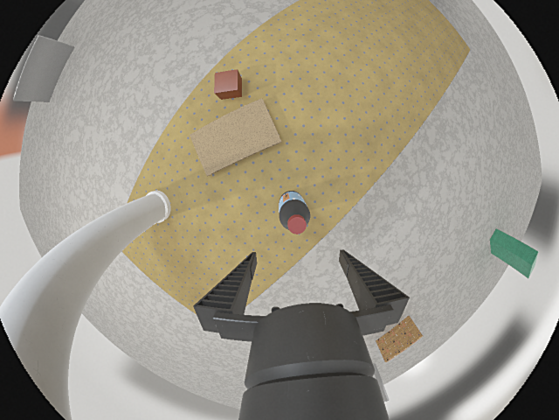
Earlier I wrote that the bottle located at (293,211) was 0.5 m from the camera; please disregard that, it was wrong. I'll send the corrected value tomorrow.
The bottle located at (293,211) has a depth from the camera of 0.321 m.
